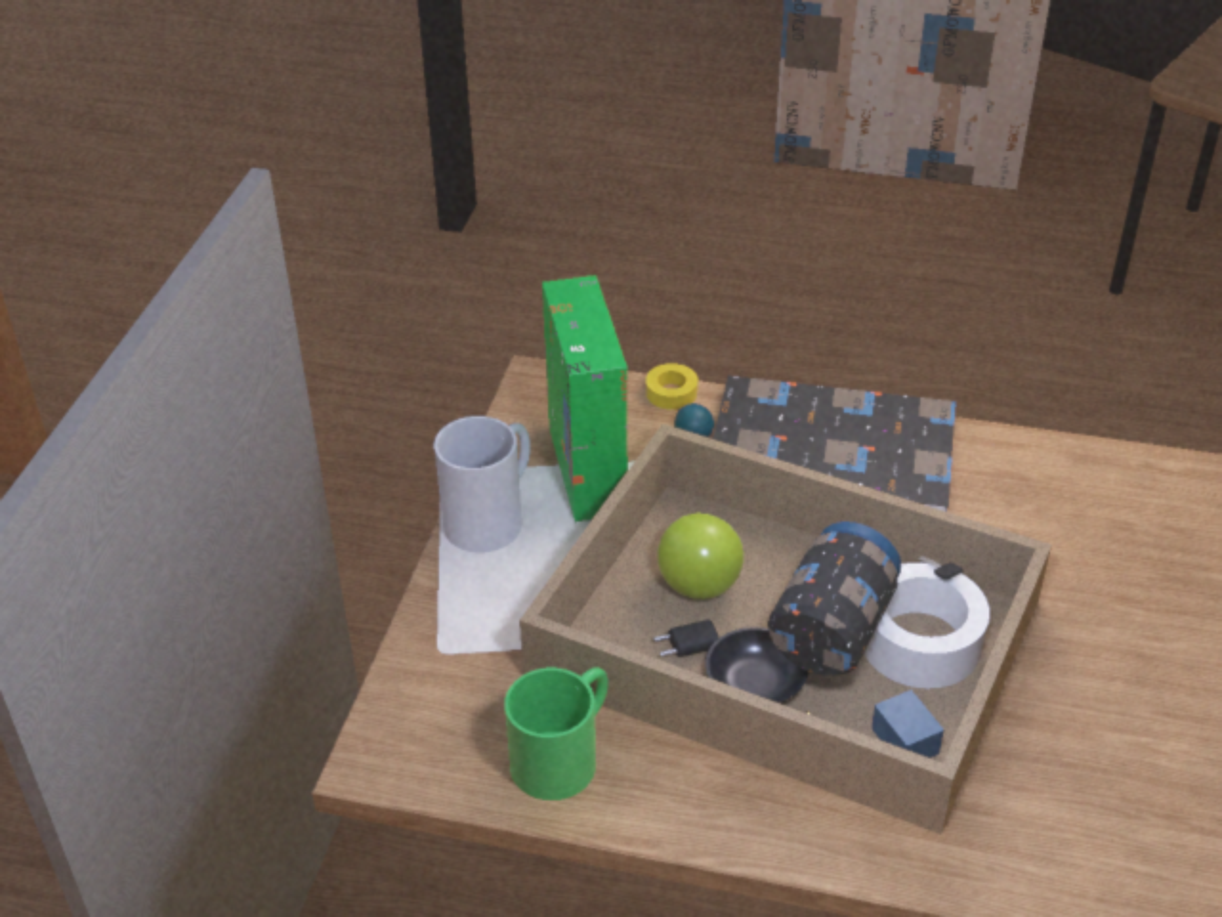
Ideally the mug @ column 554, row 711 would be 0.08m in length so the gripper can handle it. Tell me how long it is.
0.11m.
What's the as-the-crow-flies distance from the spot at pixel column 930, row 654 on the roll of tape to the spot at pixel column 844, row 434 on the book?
0.34m.
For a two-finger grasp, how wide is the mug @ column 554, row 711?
0.07m.
